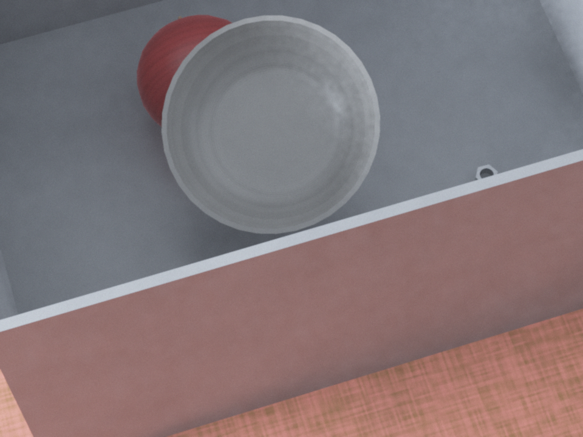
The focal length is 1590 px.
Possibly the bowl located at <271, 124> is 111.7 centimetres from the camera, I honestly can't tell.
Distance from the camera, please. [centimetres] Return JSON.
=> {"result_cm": 96}
